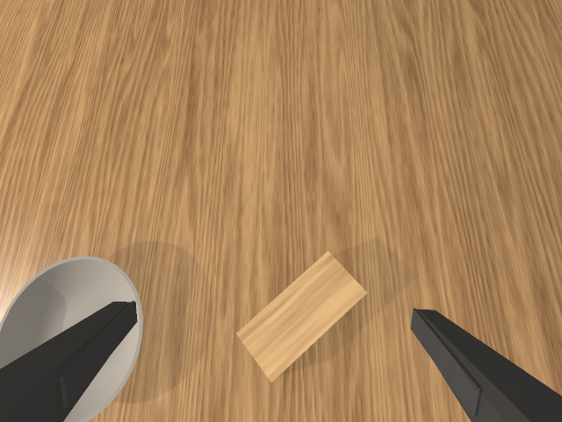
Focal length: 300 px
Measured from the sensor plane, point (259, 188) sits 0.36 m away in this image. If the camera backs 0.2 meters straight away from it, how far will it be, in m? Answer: 0.56 meters.
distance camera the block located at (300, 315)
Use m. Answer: 0.281 meters.
